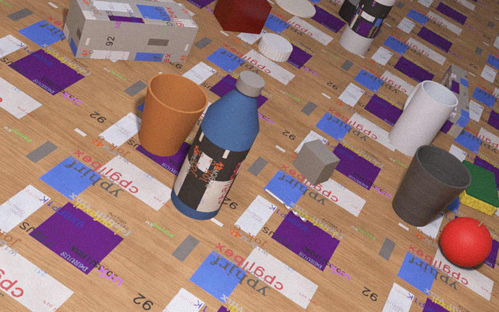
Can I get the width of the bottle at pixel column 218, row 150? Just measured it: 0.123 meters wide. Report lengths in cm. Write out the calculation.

Physical size ≈ 12.3 cm (your figure)
So the width is 12.3 cm.
